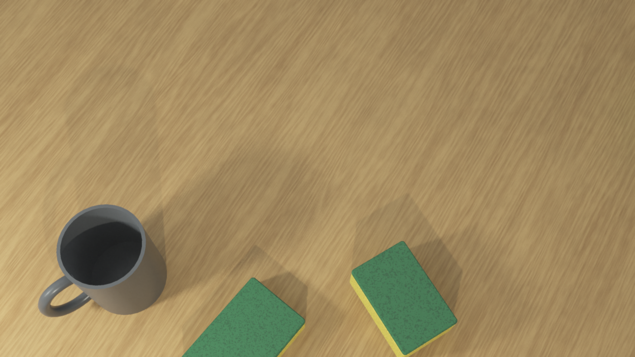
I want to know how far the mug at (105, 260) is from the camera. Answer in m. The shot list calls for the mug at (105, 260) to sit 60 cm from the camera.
0.693 m.
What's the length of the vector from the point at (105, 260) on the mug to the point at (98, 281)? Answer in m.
0.021 m.
